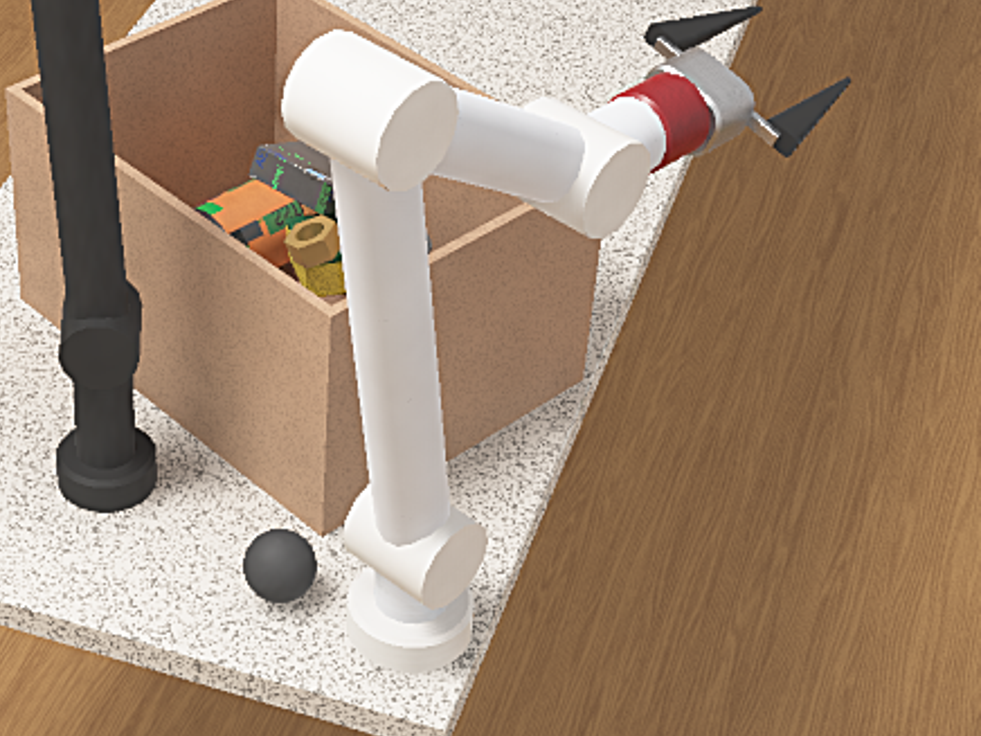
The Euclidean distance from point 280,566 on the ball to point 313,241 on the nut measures 0.27 meters.
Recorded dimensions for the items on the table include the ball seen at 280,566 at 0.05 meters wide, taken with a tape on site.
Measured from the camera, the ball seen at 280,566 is 1.56 meters away.
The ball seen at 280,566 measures 0.05 meters across.
